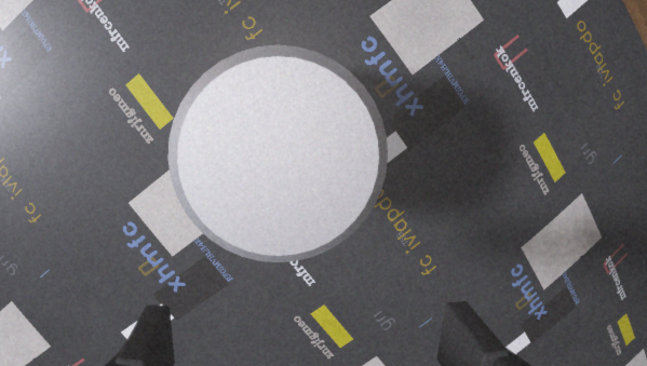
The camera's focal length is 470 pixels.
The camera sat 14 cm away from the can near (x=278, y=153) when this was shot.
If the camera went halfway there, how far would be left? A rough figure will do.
That would be 7 cm.
